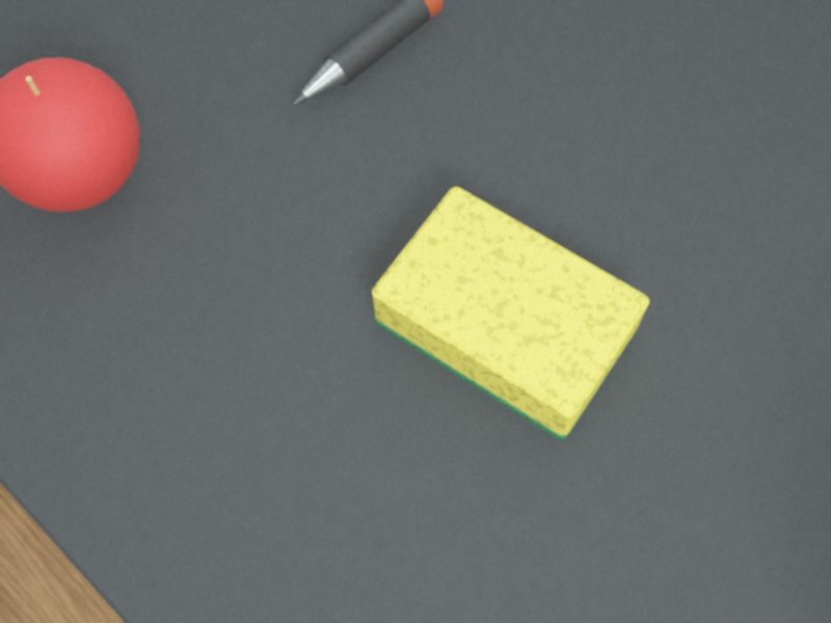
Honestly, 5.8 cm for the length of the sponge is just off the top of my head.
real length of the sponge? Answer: 10.2 cm
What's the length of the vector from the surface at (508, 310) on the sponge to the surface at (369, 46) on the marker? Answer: 16.8 cm
